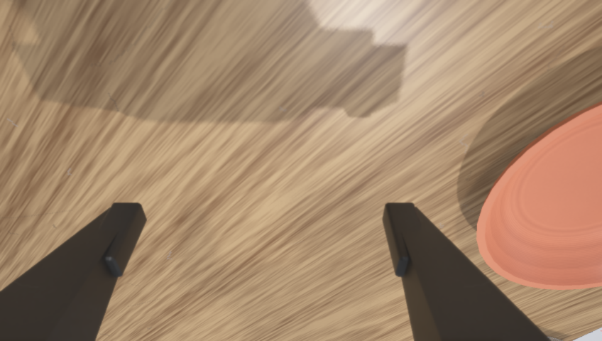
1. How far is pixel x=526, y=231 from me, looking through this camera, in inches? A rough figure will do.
6 in
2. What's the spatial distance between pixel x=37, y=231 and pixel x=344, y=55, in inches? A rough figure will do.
6 in
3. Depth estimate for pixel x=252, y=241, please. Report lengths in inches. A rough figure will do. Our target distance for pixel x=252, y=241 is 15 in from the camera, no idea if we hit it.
7 in
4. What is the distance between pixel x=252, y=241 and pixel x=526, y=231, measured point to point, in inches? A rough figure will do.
5 in
